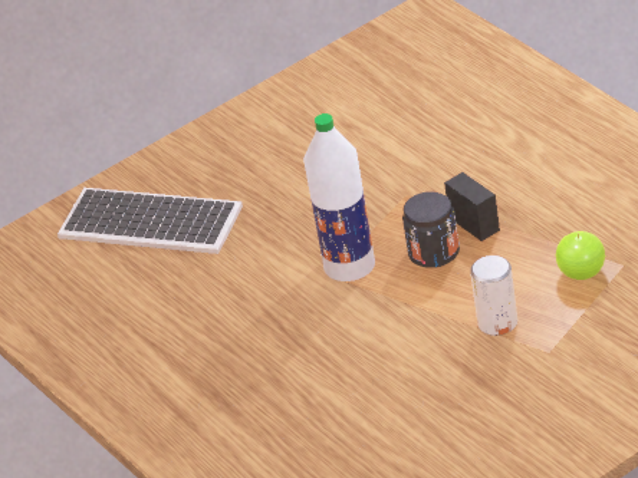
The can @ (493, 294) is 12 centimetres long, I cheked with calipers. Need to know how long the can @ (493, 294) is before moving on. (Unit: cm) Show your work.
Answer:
Actual size ≈ 12.0 cm (from the question)
No estimate is needed, so the answer is 12.0 cm.
